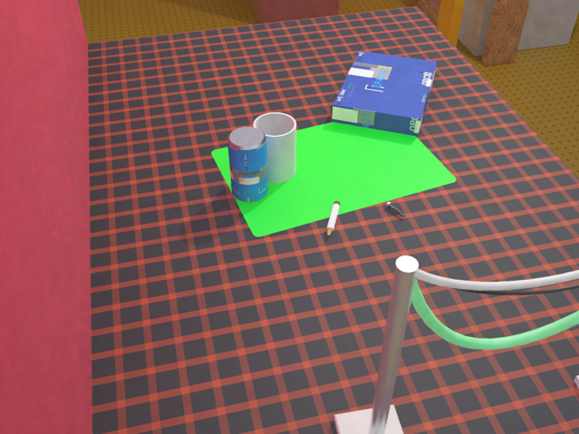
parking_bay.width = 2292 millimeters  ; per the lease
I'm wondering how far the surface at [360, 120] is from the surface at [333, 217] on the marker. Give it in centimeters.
29.8

